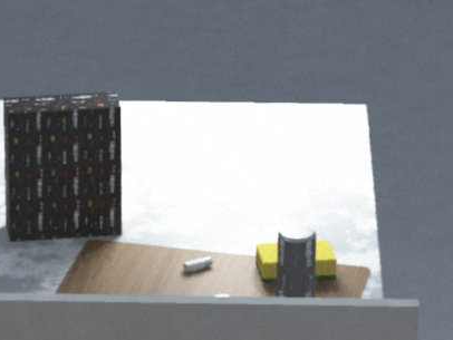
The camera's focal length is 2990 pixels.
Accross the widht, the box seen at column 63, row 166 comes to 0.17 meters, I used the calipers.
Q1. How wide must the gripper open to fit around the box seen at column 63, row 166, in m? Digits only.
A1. 0.17

